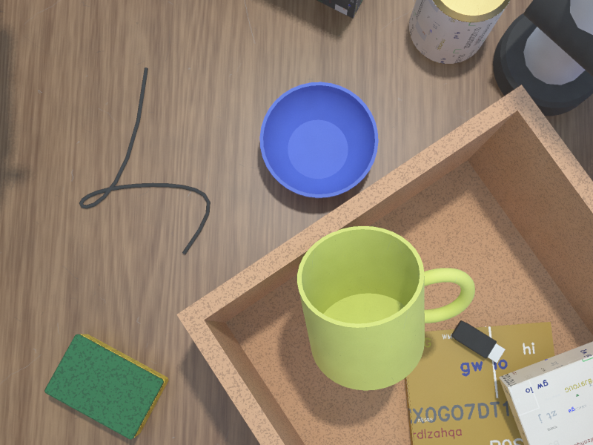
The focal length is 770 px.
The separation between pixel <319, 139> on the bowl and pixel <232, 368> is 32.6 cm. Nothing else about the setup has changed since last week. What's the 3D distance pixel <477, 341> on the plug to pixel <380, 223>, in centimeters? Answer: Straight line: 16.5 cm.
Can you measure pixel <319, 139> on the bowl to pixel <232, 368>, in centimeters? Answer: I get 32.6 cm.
